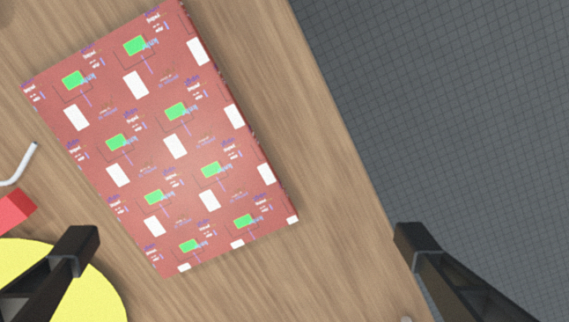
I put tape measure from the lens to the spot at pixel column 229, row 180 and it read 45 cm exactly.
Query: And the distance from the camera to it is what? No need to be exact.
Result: 45 cm.
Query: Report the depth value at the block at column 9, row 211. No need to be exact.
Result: 44 cm.
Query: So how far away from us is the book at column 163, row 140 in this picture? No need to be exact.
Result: 43 cm.
